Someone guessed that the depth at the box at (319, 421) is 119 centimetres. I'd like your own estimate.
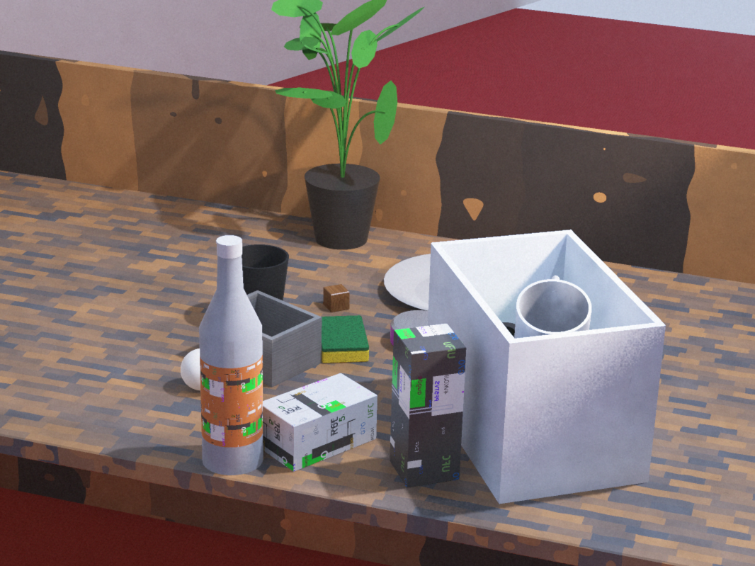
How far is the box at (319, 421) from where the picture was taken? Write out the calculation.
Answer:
Actual span: about 15.4 cm
Edges: (263, 441), (377, 400)
Span in the image = sqrt((377 - 263)^2 + (441 - 400)^2) = 121 px
Focal length: about 1610 px
Distance from the camera = focal length * actual span / span in the image = 1610 * 15.4 / 121 = 204.9 cm
